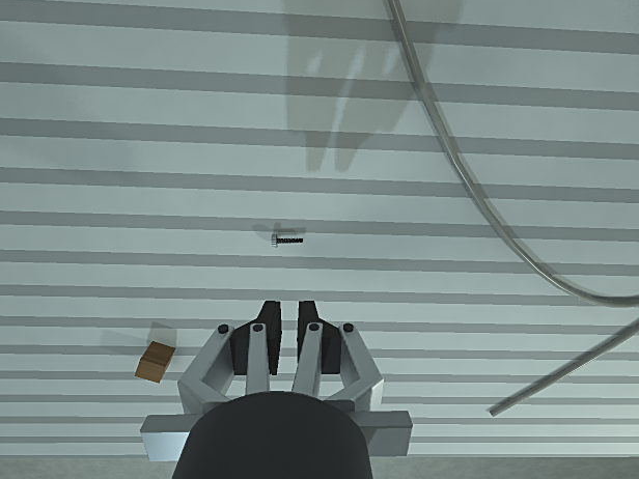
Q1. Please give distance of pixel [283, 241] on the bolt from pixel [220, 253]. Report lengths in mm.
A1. 49 mm

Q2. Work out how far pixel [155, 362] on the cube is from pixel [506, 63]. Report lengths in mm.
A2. 315 mm

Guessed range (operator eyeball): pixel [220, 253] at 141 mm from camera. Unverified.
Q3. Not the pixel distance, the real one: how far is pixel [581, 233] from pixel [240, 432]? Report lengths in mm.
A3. 263 mm

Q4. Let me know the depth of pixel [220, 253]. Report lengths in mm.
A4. 212 mm

